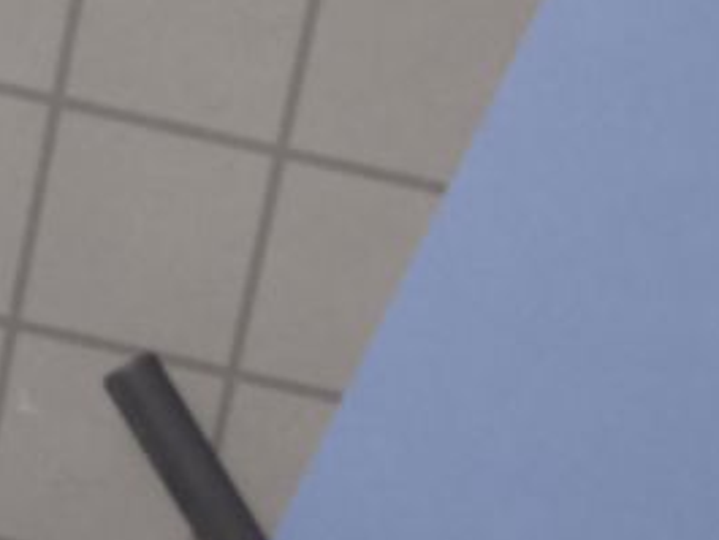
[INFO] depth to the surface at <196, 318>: 9.5 centimeters
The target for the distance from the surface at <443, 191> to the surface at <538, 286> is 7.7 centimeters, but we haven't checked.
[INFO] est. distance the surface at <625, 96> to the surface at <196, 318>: 5.3 centimeters
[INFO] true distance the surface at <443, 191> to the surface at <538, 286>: 1.5 centimeters
